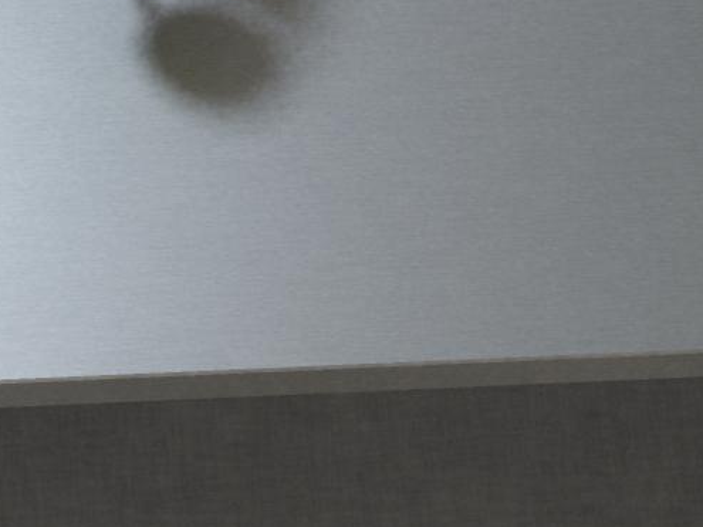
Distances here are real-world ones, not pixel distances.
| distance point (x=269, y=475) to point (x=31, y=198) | 2.2 ft |
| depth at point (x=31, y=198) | 11.4 ft |
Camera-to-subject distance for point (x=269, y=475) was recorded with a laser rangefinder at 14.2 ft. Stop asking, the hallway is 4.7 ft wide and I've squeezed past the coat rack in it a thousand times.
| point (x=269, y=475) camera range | 14.2 ft |
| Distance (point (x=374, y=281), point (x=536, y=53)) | 0.8 ft |
